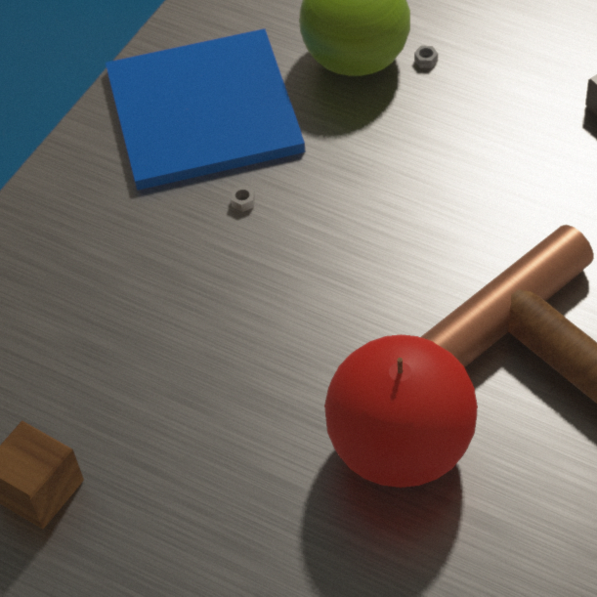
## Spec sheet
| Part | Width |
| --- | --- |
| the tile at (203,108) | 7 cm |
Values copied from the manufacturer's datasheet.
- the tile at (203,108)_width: 7 cm
